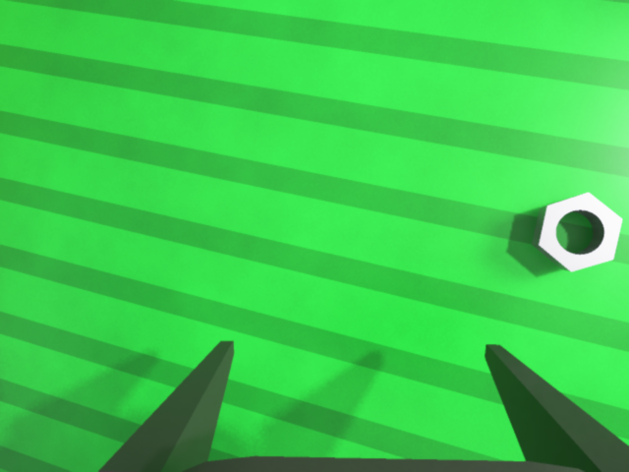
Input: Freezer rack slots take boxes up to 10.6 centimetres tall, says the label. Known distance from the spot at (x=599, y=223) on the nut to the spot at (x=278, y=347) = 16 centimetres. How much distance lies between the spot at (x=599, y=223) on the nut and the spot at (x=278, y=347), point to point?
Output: 16 centimetres
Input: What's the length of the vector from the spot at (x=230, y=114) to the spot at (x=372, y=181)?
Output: 8.3 centimetres
